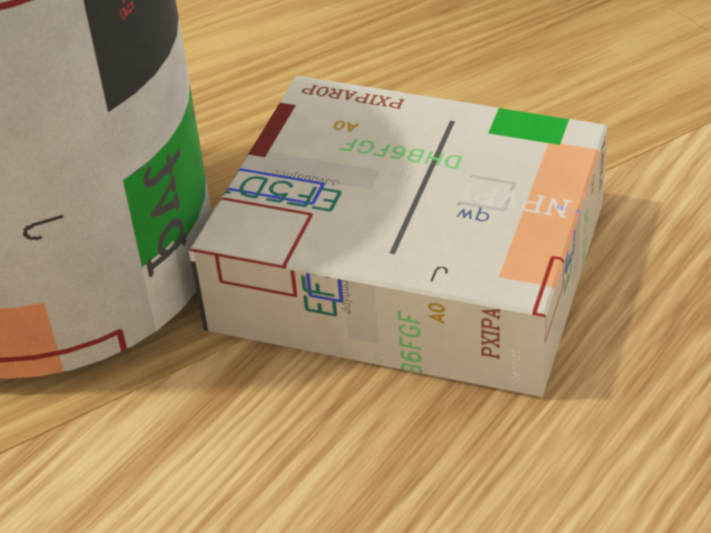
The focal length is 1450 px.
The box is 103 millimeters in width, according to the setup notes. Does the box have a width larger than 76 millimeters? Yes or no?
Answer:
Yes.
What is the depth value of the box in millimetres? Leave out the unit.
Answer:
391
